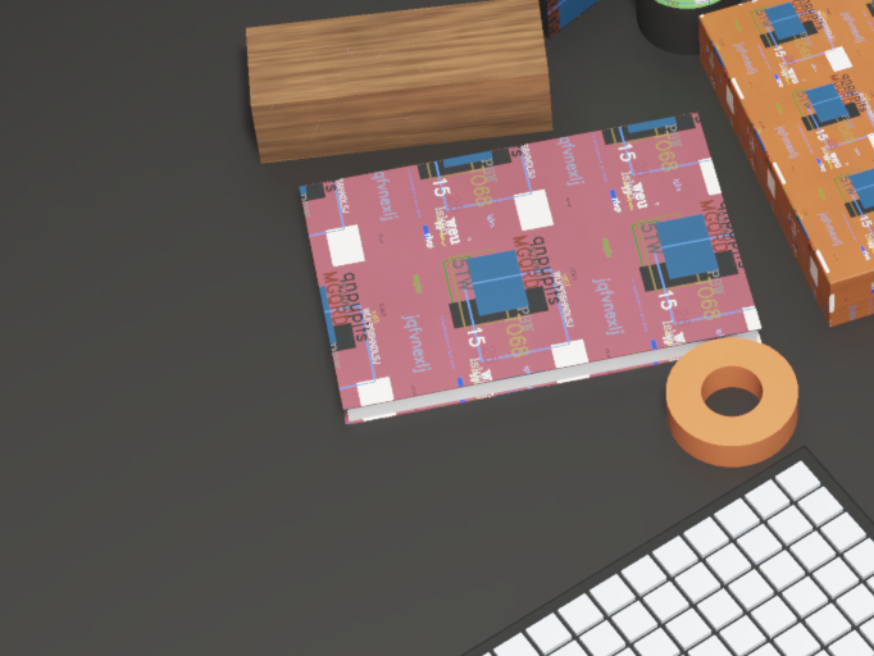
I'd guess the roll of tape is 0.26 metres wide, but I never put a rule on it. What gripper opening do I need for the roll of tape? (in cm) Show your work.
Distance ≈ 179.9 cm
Edge pixels: (667, 402), (797, 402)
Size in the image = 797 − 667 = 130 px
Focal length ≈ 3500 px
Actual size = distance × size in the image ÷ focal length = 179.9 × 130 ÷ 3500 = 6.7 cm
